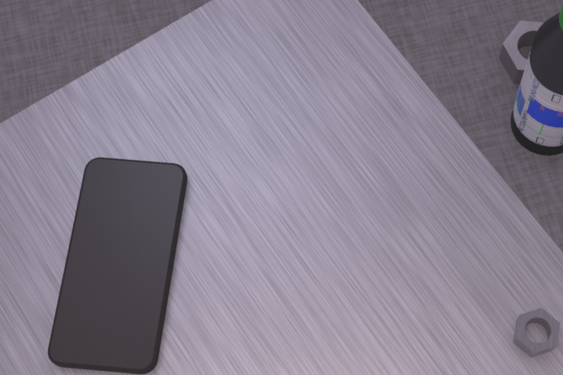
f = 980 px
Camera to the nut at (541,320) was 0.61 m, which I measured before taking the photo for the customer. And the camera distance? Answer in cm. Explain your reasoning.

Depth = 61.0 cm (from the question)
No estimate is needed, so the answer is 61.0 cm.
